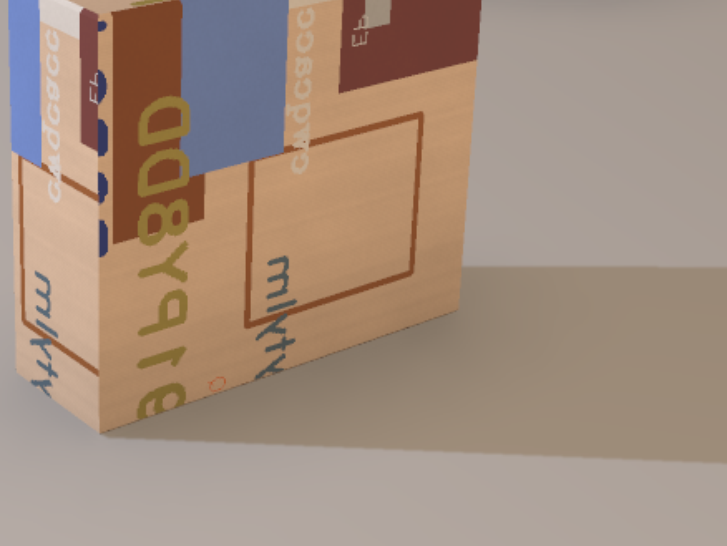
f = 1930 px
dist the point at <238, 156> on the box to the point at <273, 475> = 5.7 cm
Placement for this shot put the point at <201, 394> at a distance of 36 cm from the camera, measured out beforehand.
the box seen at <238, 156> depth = 34.5 cm
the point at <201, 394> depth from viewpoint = 36 cm
